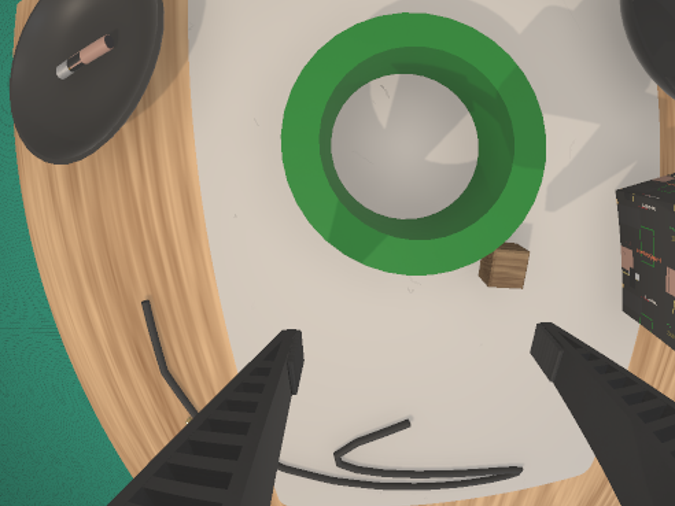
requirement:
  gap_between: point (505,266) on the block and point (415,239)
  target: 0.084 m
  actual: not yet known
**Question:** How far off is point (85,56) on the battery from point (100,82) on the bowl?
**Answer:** 0.02 m.

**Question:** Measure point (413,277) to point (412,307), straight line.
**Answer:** 0.018 m.

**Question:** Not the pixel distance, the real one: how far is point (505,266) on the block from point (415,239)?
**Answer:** 0.06 m.

